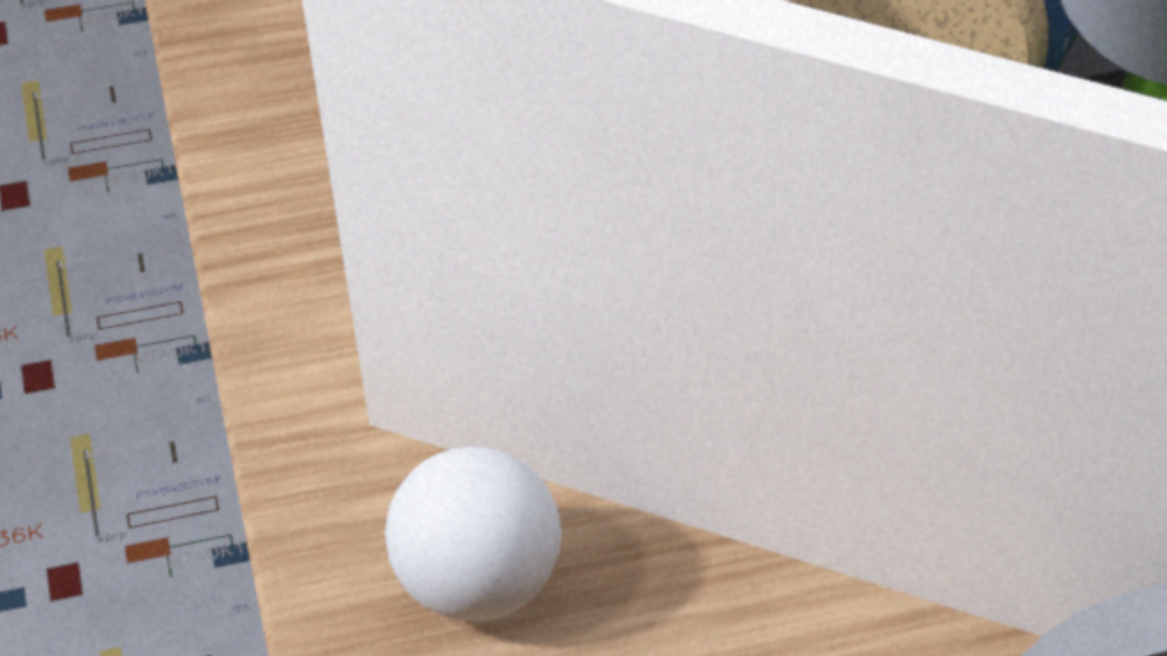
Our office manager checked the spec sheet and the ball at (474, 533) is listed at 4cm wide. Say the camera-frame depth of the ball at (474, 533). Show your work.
Real size ~ 4.0 cm (given)
Edges: (411, 595), (535, 471)
Size in the image = sqrt((535 - 411)**2 + (595 - 471)**2) = 175 px
Focal length ~ 2630 px
Distance from the camera = focal length * real size / size in the image = 2630 * 4.0 / 175 = 60.1 cm
